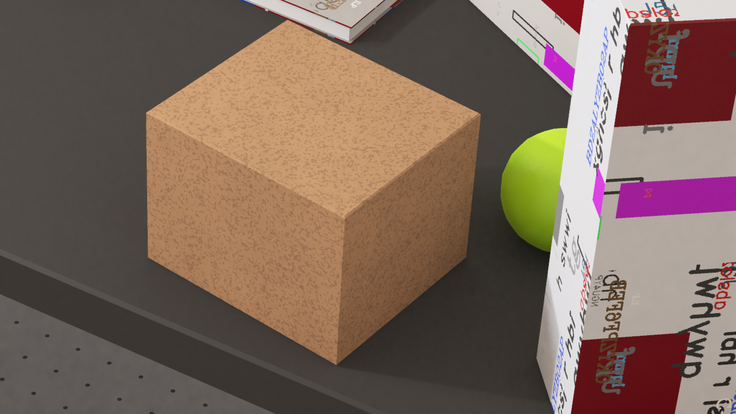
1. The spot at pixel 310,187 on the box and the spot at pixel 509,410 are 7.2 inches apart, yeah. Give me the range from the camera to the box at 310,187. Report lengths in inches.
52
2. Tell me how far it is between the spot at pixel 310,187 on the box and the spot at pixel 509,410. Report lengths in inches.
7.2
